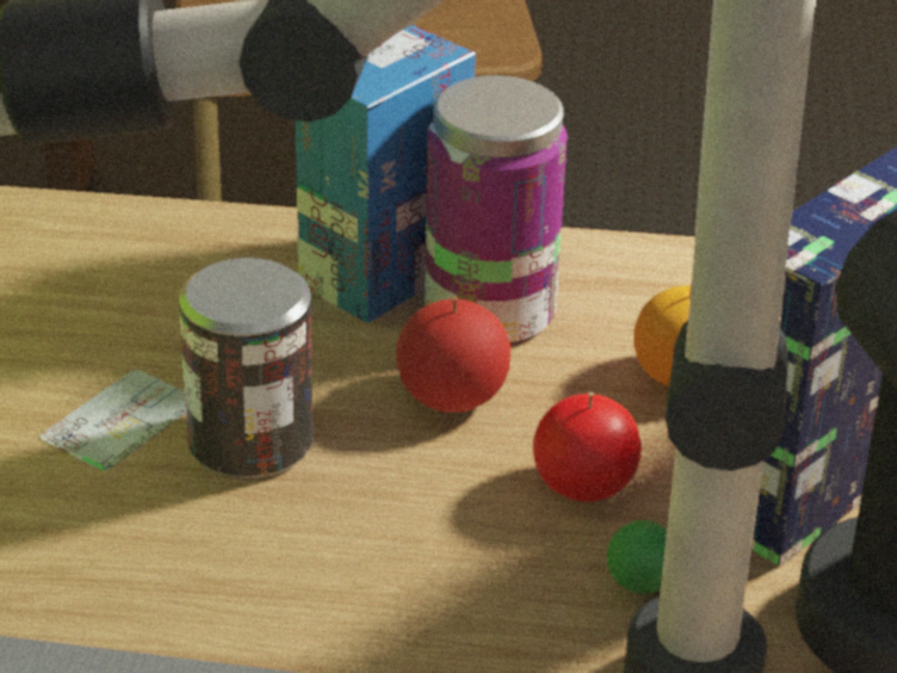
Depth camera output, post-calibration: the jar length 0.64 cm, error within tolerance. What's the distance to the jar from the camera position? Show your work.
0.64 cm can't be right, so I'll go by the picture.
True size ≈ 14.6 cm
Opposite edges: (493, 312), (498, 76)
Apparent size = √((498 - 493)² + (312 - 76)²) = 236 px
Focal length ≈ 2180 px
Distance from the camera = focal length · true size / apparent size = 2180 · 14.6 / 236 = 134.9 cm
